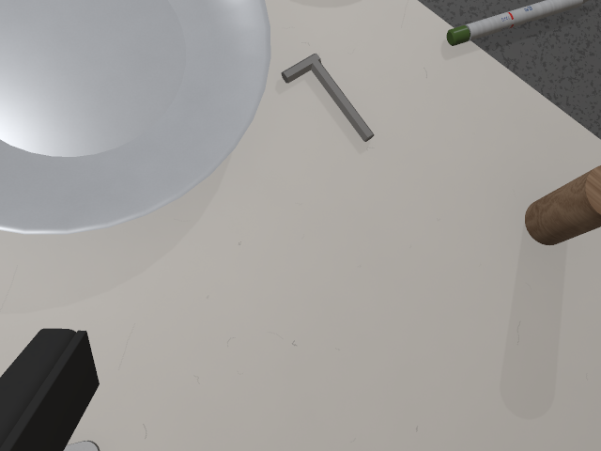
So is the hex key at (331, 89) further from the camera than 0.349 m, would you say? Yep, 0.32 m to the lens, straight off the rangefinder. no
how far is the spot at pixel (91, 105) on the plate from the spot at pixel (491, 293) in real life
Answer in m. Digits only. 0.222
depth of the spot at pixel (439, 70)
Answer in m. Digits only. 0.337
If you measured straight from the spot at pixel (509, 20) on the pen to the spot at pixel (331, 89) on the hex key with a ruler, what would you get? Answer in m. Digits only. 0.114
